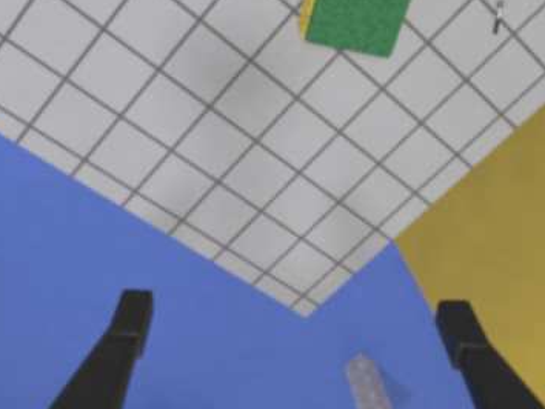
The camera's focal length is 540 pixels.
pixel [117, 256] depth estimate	1561 mm
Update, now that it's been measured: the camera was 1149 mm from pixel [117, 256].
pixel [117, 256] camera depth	1149 mm
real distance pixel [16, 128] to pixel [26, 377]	1210 mm
